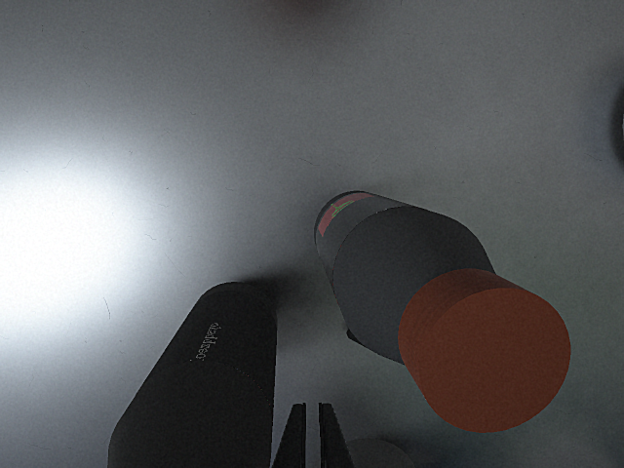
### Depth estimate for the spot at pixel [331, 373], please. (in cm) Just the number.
22.3

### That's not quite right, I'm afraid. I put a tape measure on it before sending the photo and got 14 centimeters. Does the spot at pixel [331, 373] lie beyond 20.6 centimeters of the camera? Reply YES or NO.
NO.

